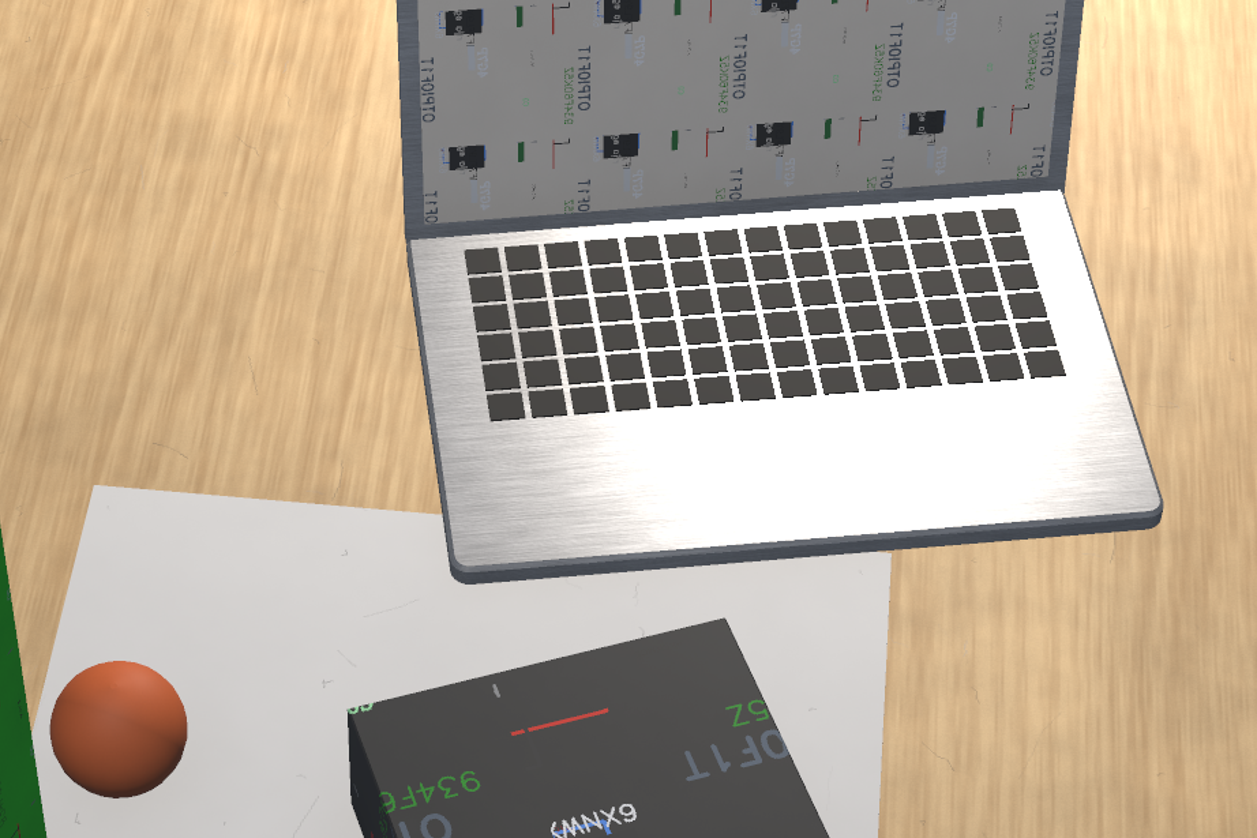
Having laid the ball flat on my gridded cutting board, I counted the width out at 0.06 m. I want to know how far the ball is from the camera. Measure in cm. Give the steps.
Actual span = 6.0 cm (as stated)
Opposite edges: (71, 682), (167, 777)
Span in the image = sqrt((167 - 71)**2 + (777 - 682)**2) = 135 px
Focal length ~ 3540 px
Distance from the camera = focal length * actual span / span in the image = 3540 * 6.0 / 135 = 157.3 cm
